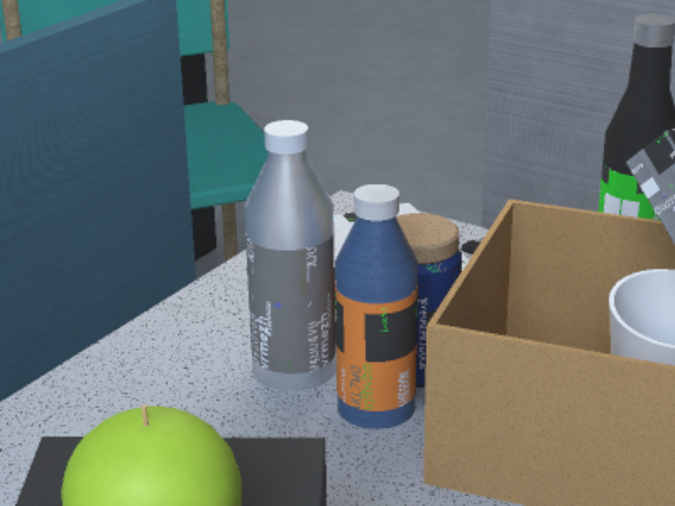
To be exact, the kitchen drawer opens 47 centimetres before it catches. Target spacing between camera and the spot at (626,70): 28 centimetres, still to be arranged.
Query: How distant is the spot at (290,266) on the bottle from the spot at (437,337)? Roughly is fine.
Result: 15 centimetres
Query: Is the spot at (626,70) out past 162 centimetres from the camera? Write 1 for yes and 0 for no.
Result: 1
